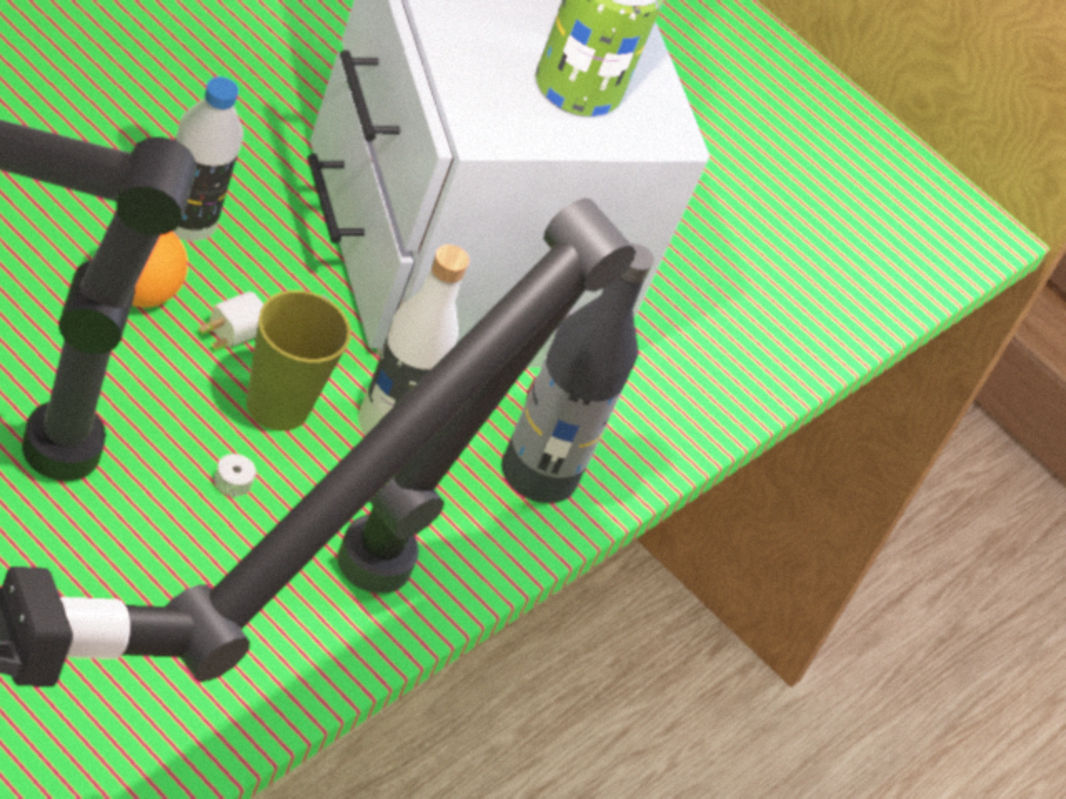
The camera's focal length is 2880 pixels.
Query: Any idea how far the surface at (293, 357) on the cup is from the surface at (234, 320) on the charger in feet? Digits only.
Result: 0.5
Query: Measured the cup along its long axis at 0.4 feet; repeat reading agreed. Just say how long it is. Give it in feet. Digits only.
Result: 0.4
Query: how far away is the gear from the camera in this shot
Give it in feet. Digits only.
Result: 8
